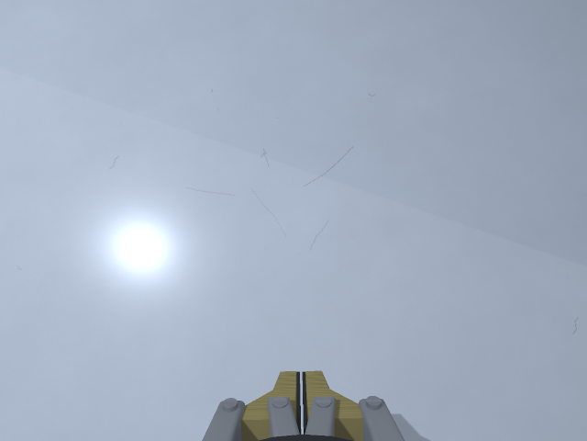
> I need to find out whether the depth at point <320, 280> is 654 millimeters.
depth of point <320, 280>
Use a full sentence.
Measured from the camera, point <320, 280> is 212 millimeters away.
